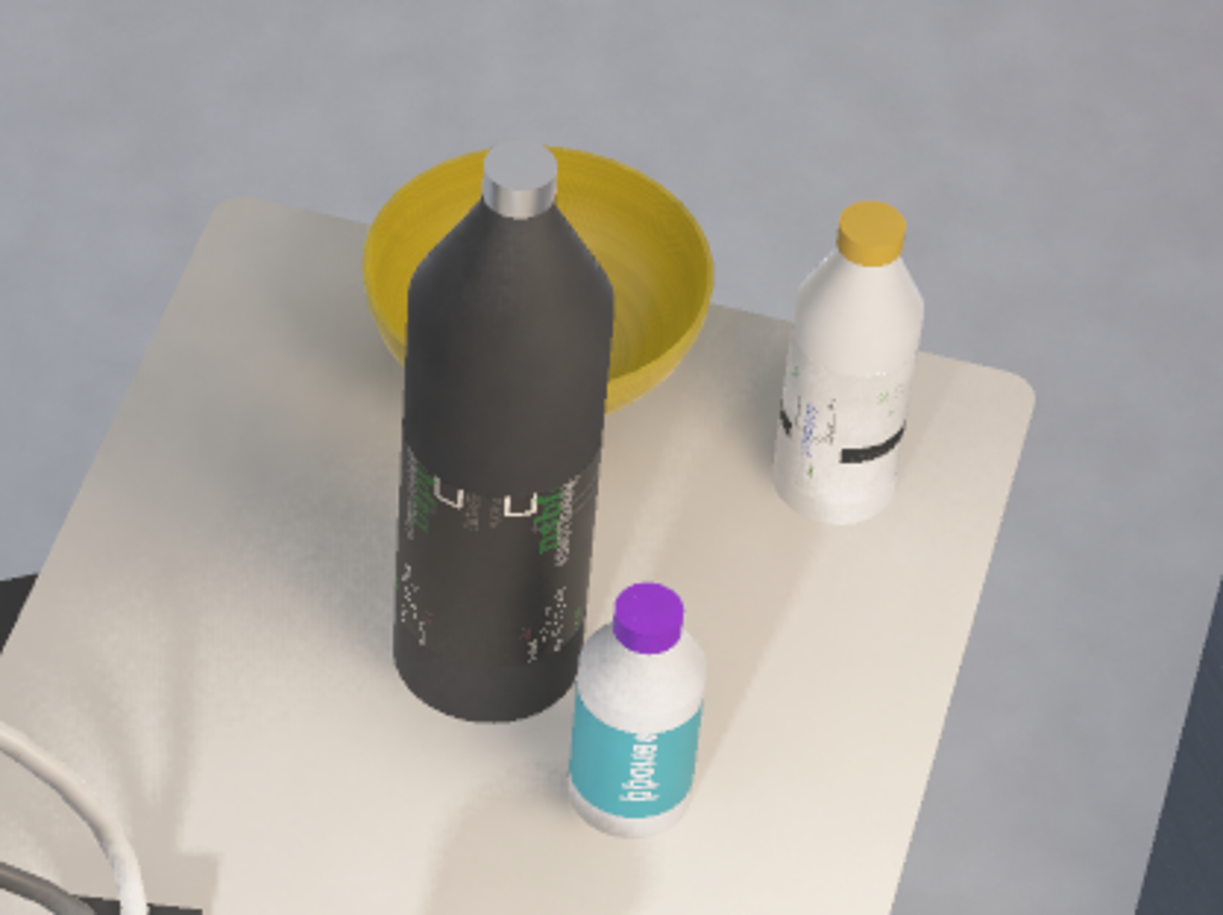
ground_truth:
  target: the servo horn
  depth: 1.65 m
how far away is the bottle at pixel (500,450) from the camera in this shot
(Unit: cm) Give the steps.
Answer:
Physical size ≈ 8.6 cm
Endpoints: (404, 426), (603, 437)
Size in pixels = √((603 - 404)² + (437 - 426)²) = 199 px
Focal length ≈ 4340 px
Distance = focal length · physical size / size in pixels = 4340 · 8.6 / 199 = 187.6 cm
